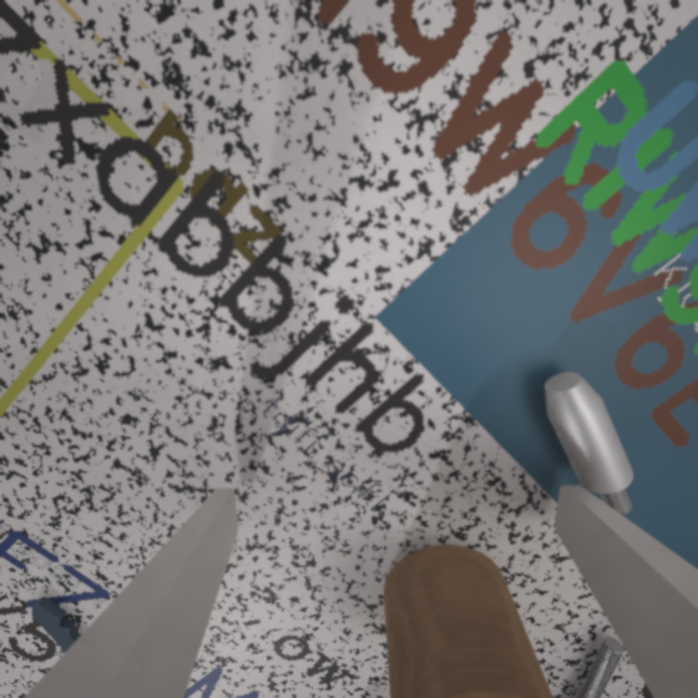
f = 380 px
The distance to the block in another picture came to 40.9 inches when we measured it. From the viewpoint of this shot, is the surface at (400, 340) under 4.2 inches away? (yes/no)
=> yes
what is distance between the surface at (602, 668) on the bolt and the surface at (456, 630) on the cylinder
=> 2.6 inches
